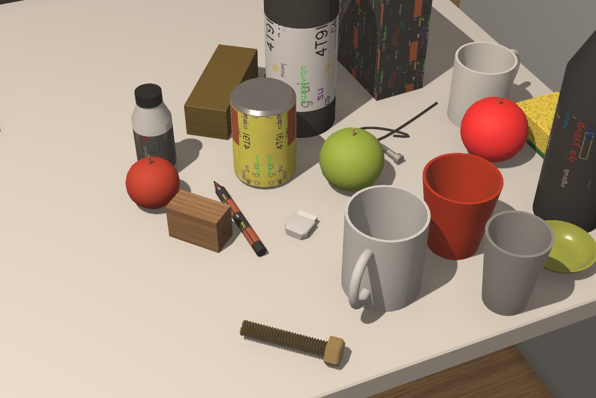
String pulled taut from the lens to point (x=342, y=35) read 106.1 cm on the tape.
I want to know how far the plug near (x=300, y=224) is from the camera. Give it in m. It's 0.851 m away.
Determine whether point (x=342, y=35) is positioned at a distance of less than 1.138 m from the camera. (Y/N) Y
